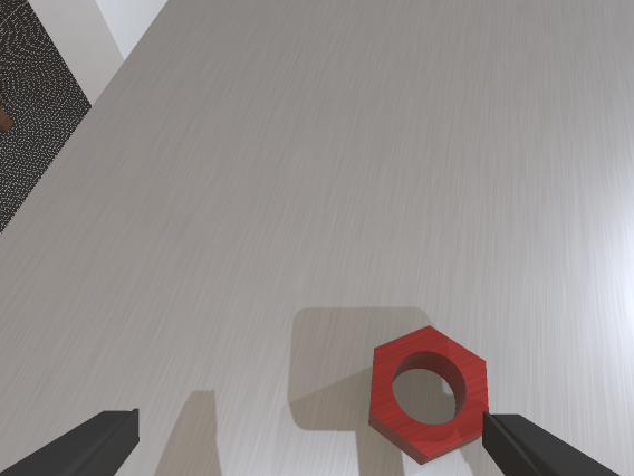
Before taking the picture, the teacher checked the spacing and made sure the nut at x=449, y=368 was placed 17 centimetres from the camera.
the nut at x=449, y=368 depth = 17 centimetres
